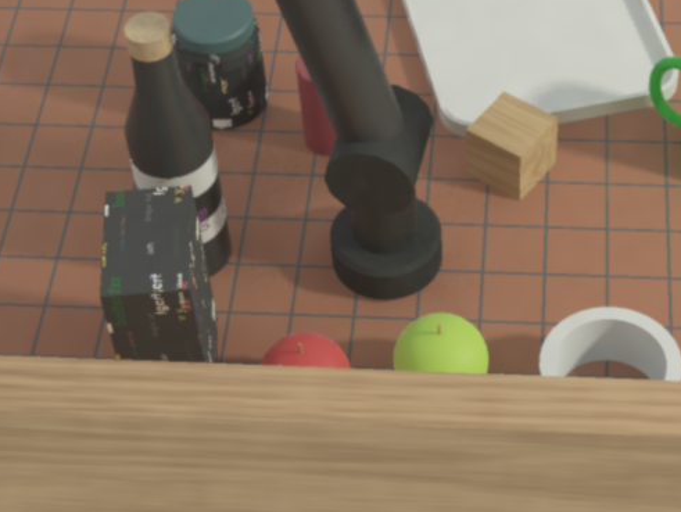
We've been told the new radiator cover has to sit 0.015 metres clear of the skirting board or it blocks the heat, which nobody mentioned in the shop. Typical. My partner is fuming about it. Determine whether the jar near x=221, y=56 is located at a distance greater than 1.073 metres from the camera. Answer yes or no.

yes

